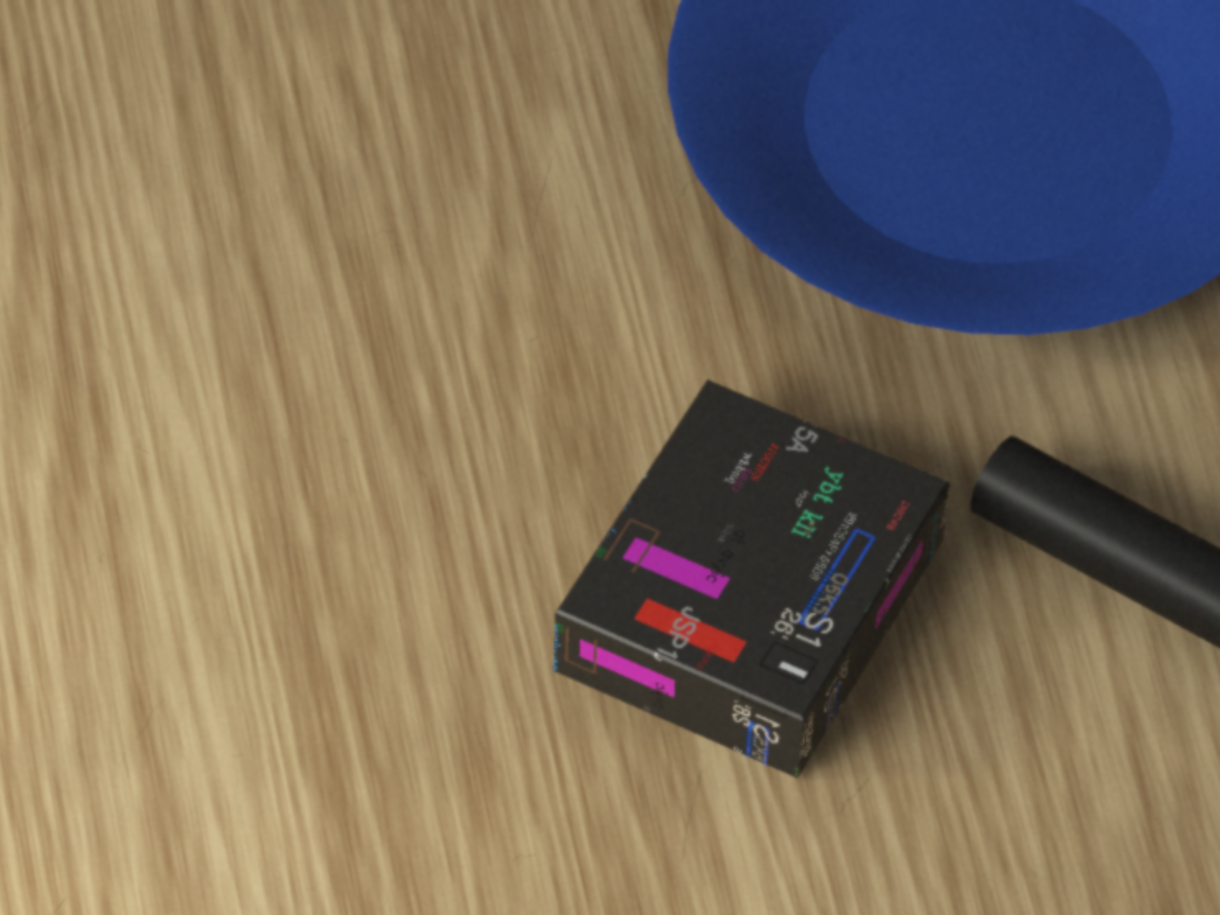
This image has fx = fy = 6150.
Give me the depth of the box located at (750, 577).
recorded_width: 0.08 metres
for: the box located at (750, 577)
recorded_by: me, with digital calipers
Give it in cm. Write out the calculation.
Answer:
Actual span ≈ 8.0 cm (as stated)
Edges: (629, 501), (875, 651)
Apparent span = √((875 − 629)² + (651 − 501)²) = 288 px
Depth = focal length × actual span ÷ apparent span = 6150 × 8.0 ÷ 288 = 170.8 cm
